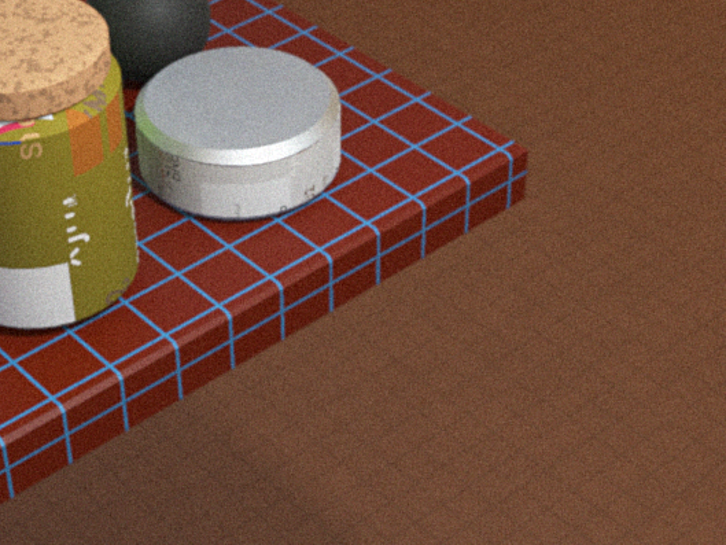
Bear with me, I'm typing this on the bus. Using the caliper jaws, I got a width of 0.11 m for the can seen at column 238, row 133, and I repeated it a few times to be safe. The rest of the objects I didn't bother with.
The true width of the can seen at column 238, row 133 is 0.11 m.
